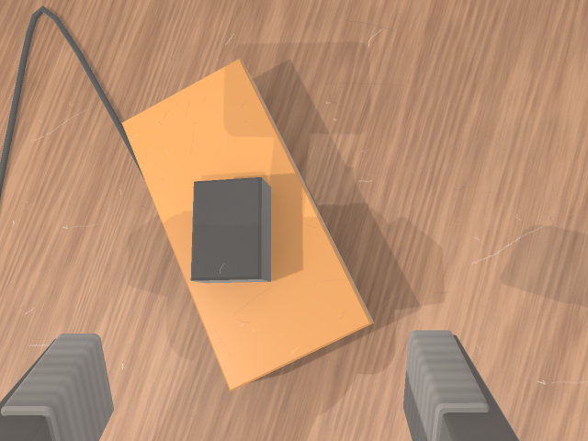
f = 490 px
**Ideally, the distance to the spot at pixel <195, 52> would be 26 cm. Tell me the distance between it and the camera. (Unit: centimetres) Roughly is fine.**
27

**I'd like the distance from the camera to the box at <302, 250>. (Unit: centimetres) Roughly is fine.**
21

